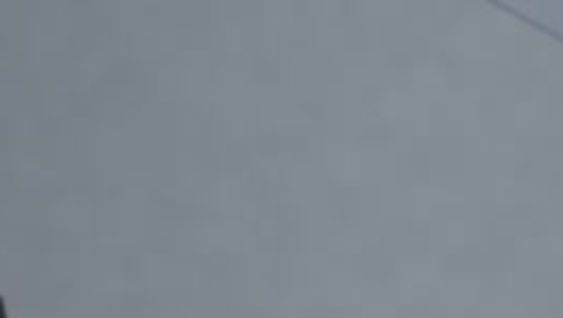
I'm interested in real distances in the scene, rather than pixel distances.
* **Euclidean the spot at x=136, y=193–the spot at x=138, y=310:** 6.8 inches
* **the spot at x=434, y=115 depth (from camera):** 38.7 inches
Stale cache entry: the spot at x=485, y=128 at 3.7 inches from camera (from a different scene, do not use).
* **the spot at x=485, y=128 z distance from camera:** 38.9 inches
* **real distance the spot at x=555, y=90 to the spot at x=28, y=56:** 24.2 inches
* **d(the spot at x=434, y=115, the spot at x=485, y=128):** 2.6 inches
